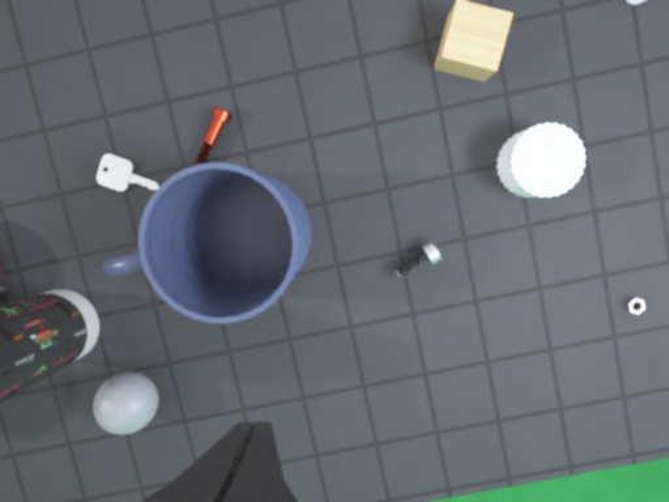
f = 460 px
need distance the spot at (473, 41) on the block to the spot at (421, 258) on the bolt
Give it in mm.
135

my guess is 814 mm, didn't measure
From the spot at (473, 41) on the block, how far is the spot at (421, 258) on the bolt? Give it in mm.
135

